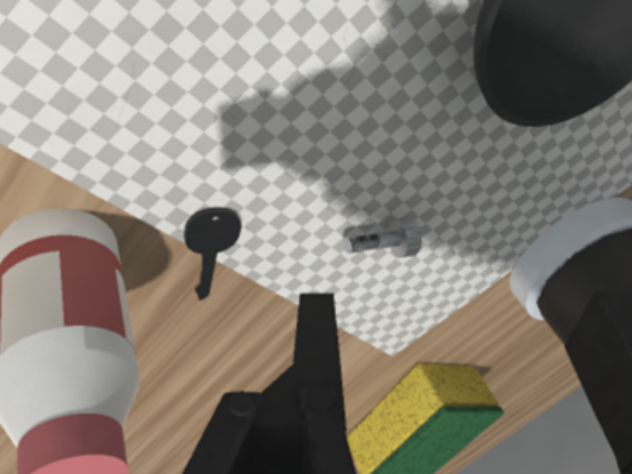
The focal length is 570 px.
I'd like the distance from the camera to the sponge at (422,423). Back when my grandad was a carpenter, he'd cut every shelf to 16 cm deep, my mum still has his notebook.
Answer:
38.8 cm
